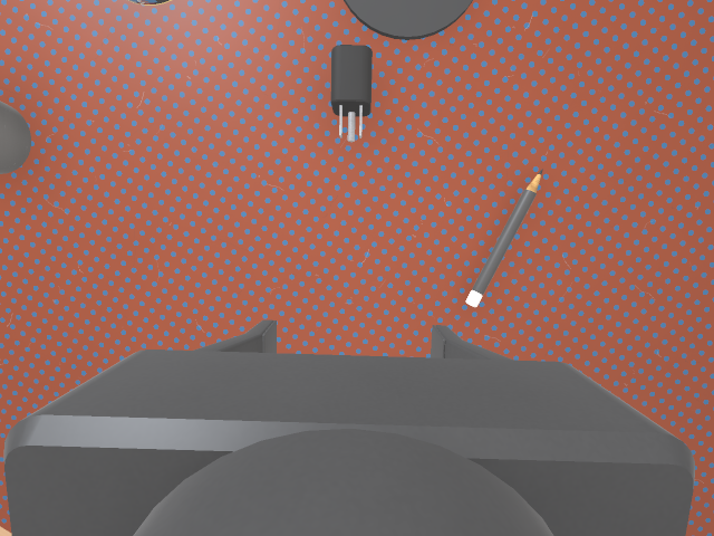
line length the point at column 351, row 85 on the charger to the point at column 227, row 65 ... 3.8 in
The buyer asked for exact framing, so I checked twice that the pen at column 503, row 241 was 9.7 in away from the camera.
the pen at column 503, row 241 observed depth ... 9.7 in
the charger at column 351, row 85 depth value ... 8.5 in
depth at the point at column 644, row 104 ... 9.6 in
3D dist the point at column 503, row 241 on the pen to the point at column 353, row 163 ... 4.7 in
